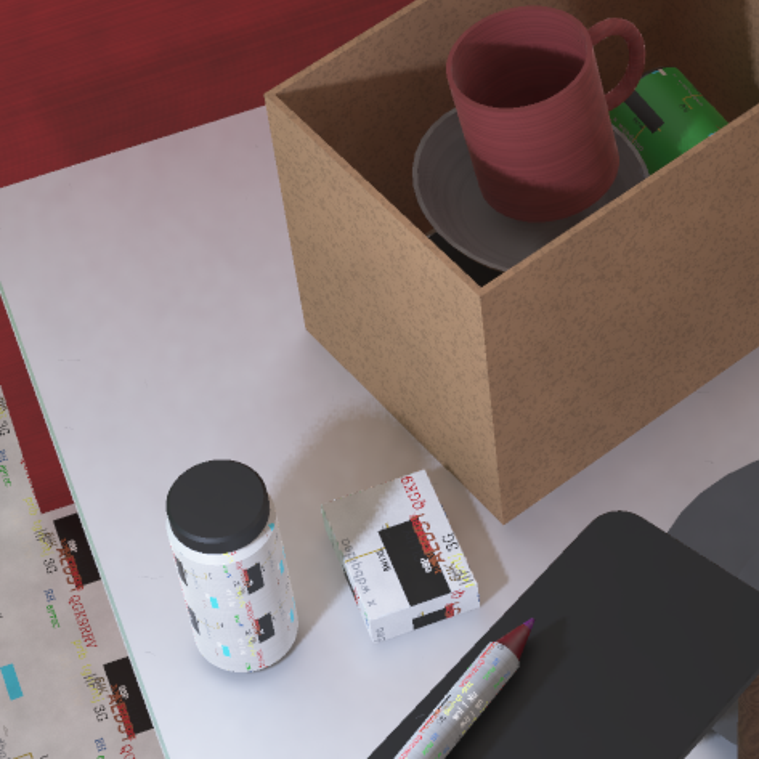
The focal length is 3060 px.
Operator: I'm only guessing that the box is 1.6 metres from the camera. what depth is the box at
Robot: 1.79 metres
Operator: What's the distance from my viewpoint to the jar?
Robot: 1.69 metres
